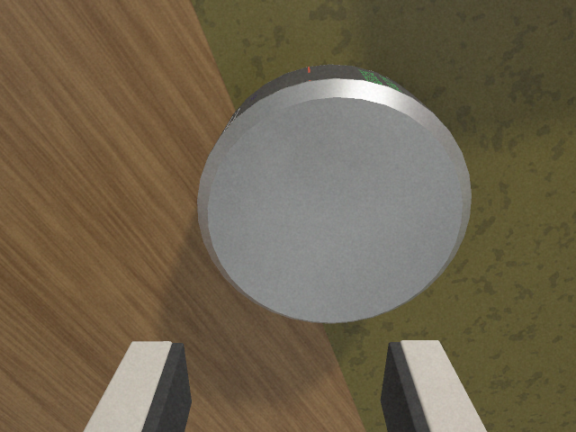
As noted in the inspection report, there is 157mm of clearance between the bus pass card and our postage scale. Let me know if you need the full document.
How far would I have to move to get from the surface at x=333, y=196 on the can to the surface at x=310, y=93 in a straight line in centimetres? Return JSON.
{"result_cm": 3}
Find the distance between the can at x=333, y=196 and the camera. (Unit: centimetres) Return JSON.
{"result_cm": 12.4}
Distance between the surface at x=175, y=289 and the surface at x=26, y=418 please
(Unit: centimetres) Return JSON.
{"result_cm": 12.5}
